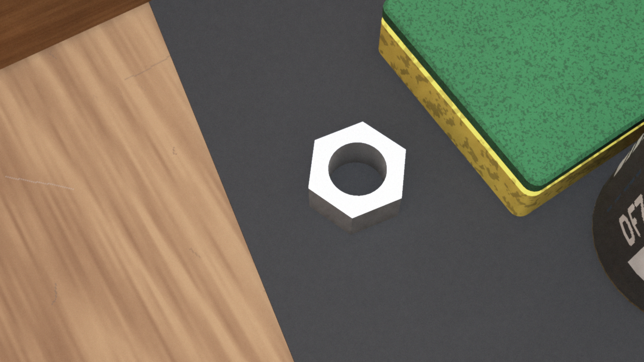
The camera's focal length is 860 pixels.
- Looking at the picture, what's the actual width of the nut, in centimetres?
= 2.6
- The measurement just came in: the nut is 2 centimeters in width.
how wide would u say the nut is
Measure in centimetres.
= 2
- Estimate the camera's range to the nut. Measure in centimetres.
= 19.3
